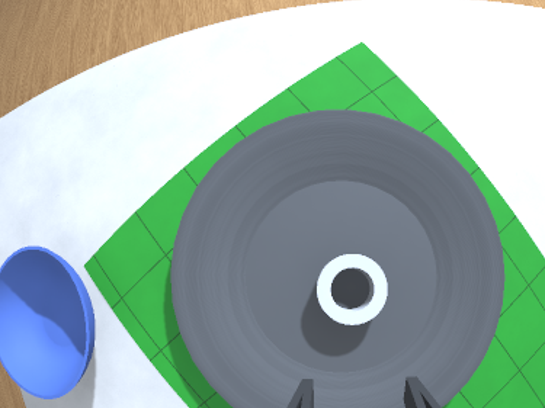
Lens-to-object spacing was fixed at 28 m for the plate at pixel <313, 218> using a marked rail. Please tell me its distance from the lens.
That 28 m doesn't fit this picture. I'd estimate 27.5 cm.
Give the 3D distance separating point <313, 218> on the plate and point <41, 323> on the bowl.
27.7 cm
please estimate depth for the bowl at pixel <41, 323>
28.1 cm
